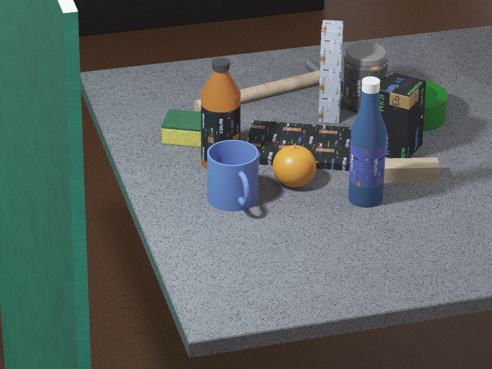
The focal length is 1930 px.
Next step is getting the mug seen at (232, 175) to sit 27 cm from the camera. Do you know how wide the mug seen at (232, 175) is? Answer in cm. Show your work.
Distance from the camera: about 326.5 cm
Endpoints: (207, 175), (257, 175)
Size in pixels = 257 - 207 = 50 px
Real size = distance from the camera * size in pixels / focal length = 326.5 * 50 / 1930 = 8.5 cm
